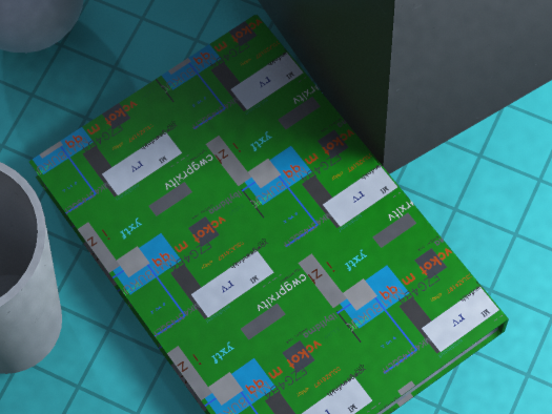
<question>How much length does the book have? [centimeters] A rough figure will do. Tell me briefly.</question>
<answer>The longest visible dimension of the book is 18cm.</answer>
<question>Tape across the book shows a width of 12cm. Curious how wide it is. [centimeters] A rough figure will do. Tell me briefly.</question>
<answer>The width of the book is 12cm.</answer>
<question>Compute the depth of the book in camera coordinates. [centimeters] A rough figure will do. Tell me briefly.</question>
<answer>The depth of the book is 66cm.</answer>
